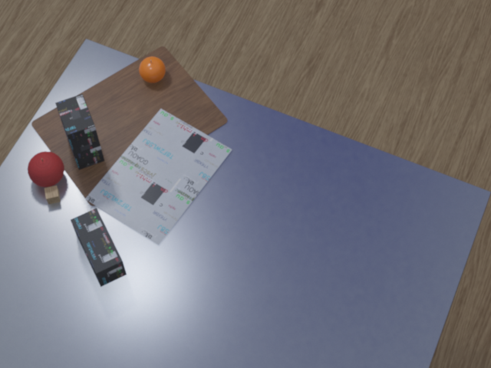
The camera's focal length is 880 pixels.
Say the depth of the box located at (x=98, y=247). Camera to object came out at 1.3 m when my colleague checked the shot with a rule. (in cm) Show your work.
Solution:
Distance = 130.0 cm (as stated)
There's nothing to calculate: the depth is 130.0 cm.
